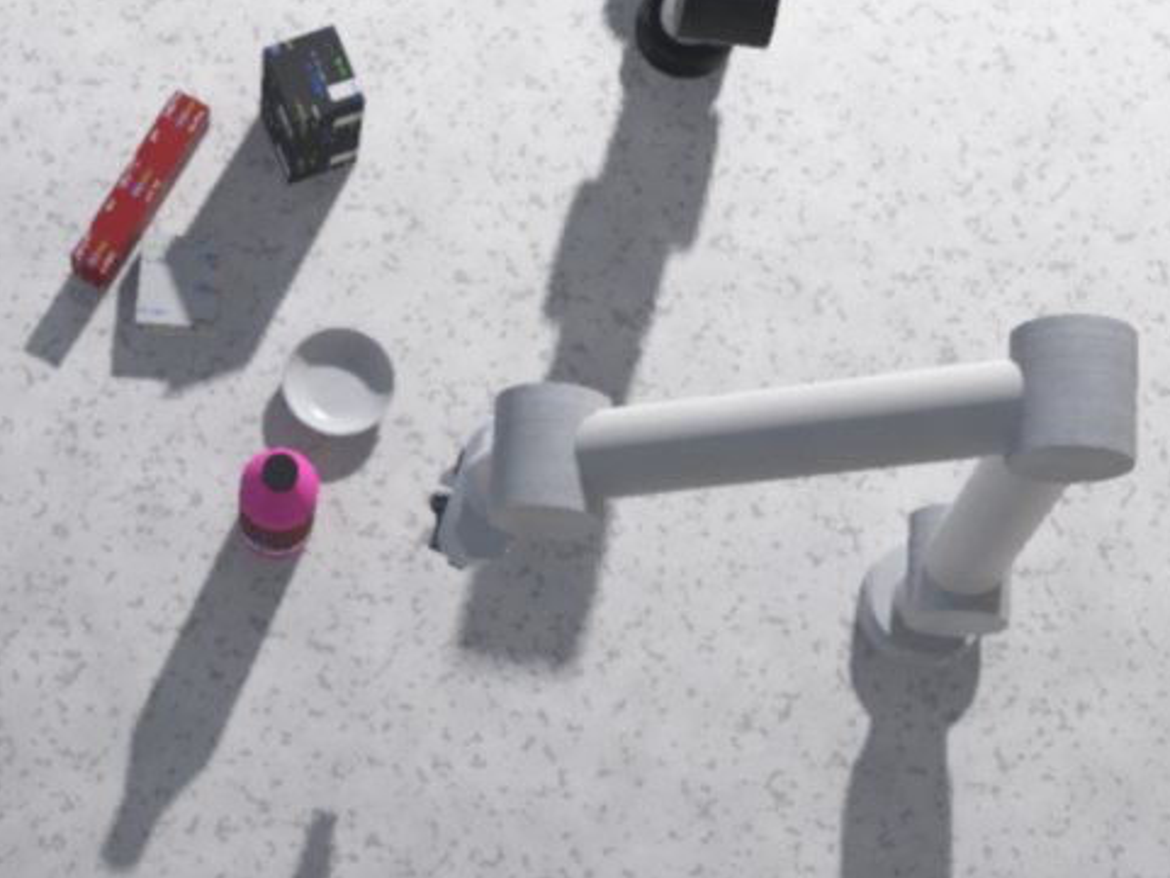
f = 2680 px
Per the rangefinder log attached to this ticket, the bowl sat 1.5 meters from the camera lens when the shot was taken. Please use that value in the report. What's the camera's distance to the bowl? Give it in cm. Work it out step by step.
Depth: about 150.0 cm (given)
So the depth is 150.0 cm.
